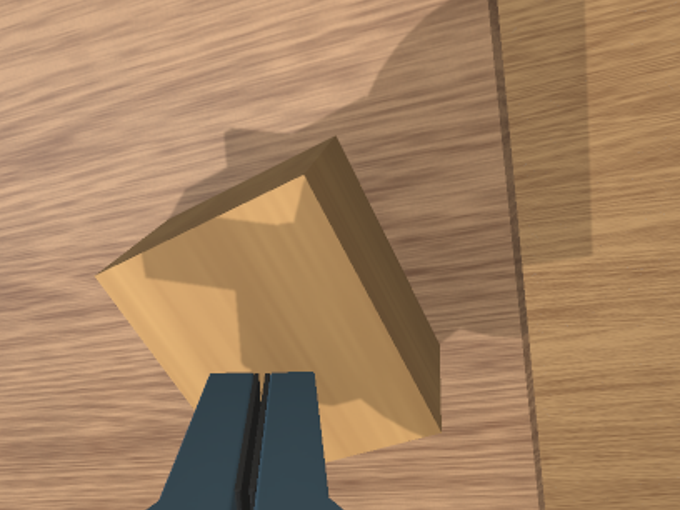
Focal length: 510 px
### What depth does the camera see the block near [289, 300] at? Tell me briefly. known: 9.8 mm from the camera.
I think there's been a mix-up: it looks like 9.8 centimeters, not 9.8 mm.

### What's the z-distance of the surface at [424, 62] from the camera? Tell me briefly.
Its depth is about 10.8 centimeters.

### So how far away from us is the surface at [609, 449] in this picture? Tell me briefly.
I'd say 106.2 centimeters.

